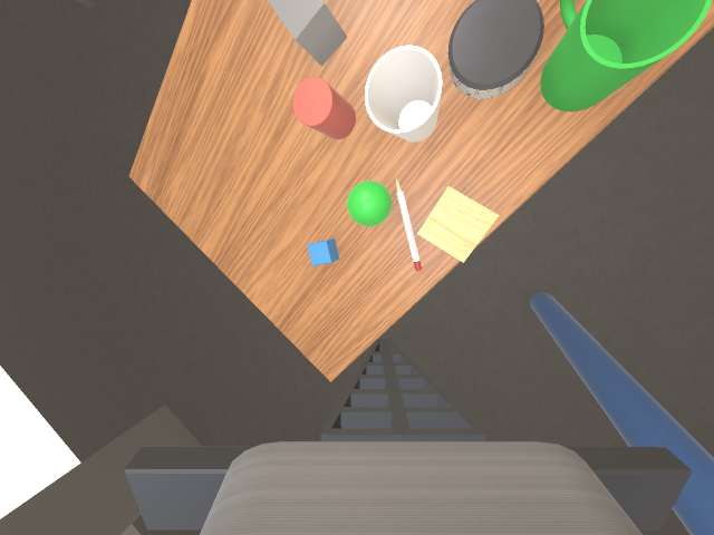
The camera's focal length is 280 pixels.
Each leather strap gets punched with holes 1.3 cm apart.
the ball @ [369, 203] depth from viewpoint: 32.4 cm.
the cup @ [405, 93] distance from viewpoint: 30.9 cm.
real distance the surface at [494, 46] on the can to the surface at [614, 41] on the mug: 11.1 cm.
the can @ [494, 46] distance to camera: 26.9 cm.
